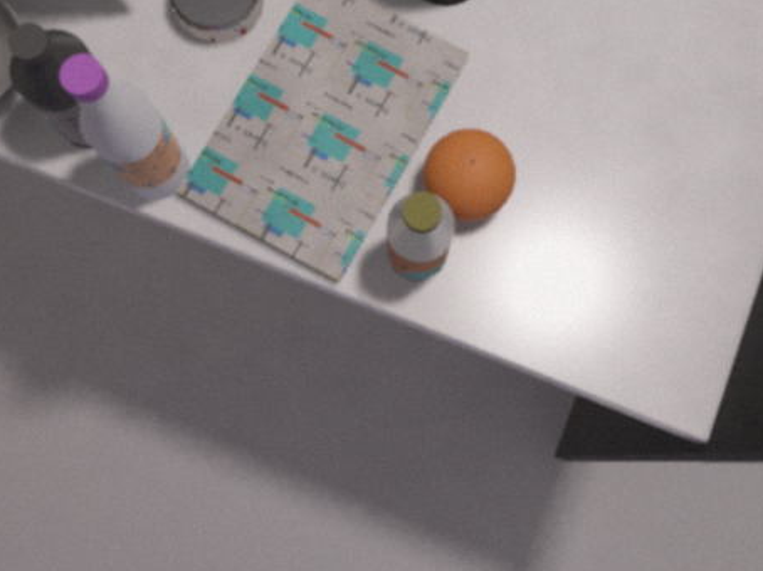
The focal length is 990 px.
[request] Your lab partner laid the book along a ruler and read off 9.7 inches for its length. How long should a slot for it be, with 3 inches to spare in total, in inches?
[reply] 12.7 inches
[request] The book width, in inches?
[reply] 6.6 inches
